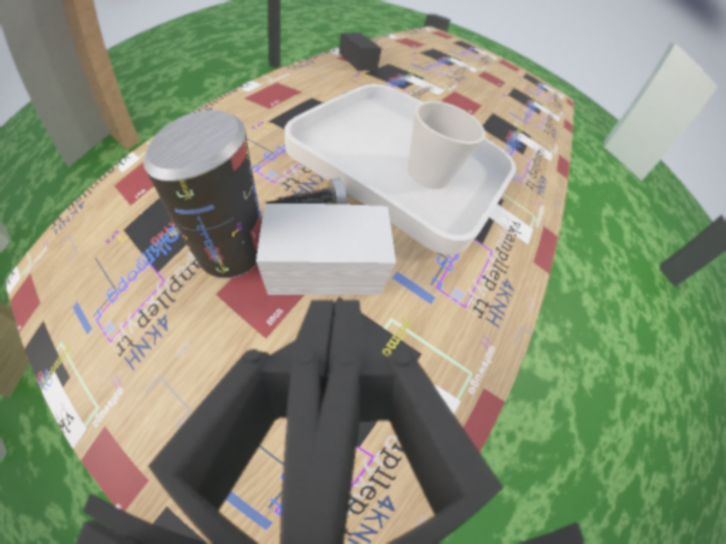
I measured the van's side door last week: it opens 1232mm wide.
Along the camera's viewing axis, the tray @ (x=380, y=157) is 326mm out.
